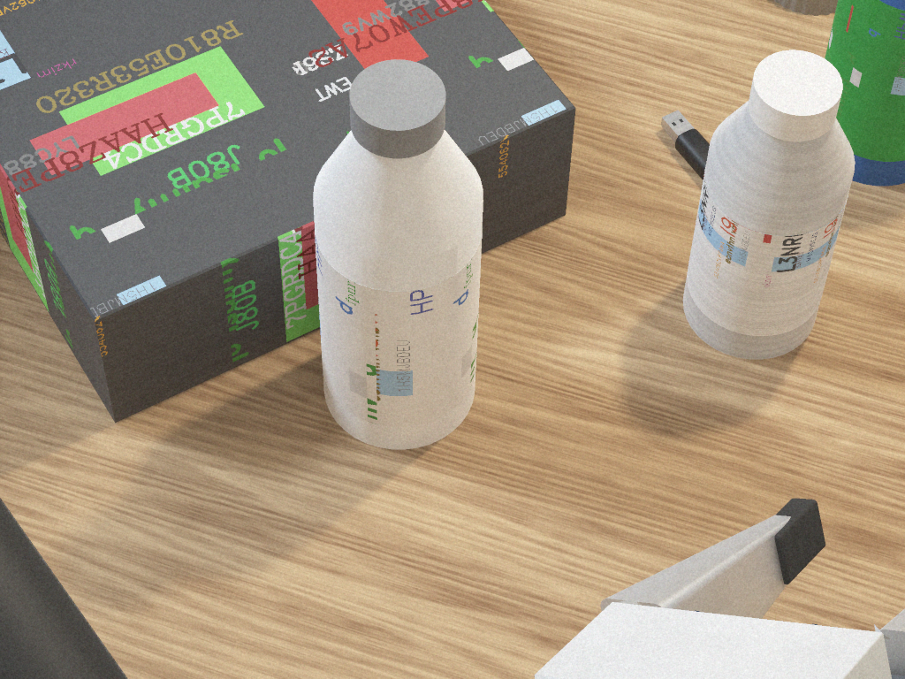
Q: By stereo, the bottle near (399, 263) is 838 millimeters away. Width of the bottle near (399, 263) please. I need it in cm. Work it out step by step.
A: Distance ≈ 83.8 cm (as stated)
Endpoints: (315, 254), (480, 254)
Size in pixels = 480 - 315 = 165 px
Focal length ≈ 2100 px
True size = distance · size in pixels / focal length = 83.8 · 165 / 2100 = 6.6 cm
